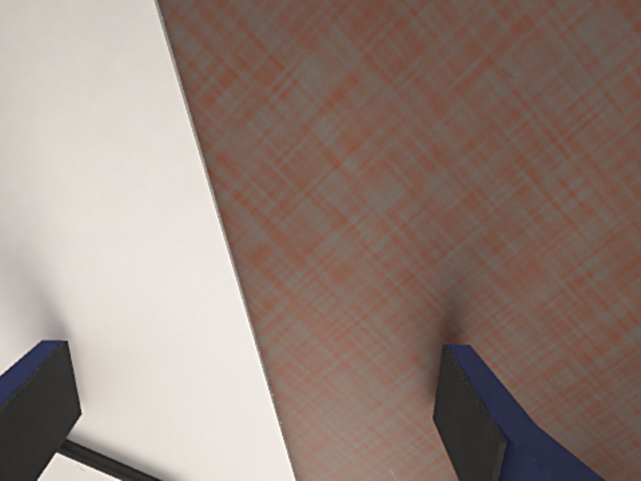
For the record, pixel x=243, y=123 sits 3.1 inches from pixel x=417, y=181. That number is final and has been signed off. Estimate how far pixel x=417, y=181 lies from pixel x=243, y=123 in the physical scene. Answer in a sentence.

That's given as 3.1 inches.

